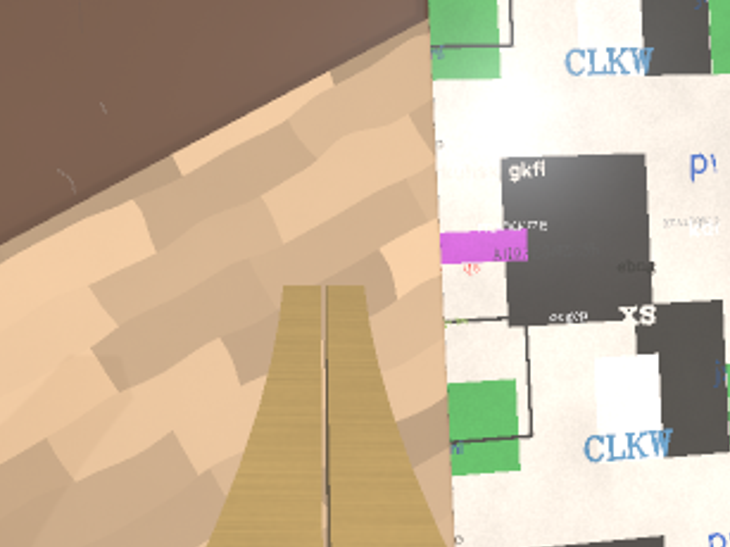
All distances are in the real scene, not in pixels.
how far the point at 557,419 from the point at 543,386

9 millimeters

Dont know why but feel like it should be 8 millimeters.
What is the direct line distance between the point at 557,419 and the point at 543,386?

9 millimeters

